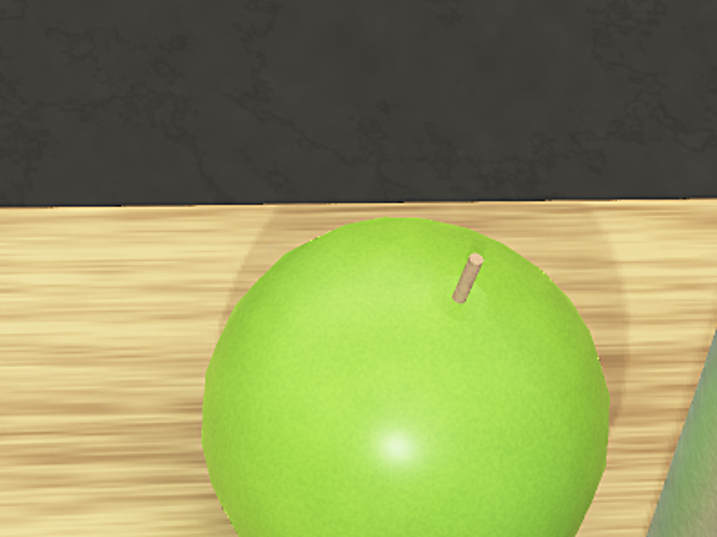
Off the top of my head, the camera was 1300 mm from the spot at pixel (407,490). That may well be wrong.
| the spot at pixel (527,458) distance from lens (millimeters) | 1010 |
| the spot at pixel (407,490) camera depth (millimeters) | 1005 |
